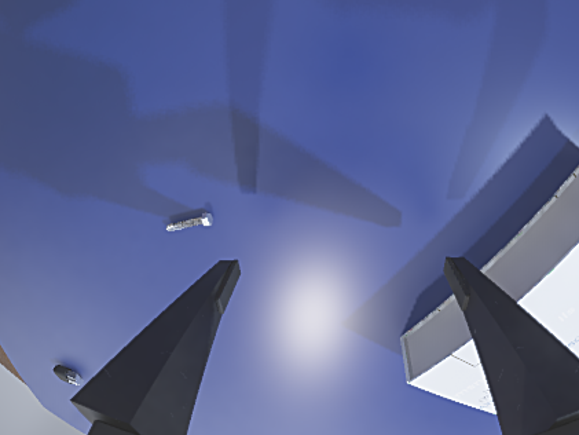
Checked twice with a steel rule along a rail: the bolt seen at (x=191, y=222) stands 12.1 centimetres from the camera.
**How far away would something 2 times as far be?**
24.2 centimetres

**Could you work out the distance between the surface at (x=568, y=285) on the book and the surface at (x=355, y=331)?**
9.5 centimetres

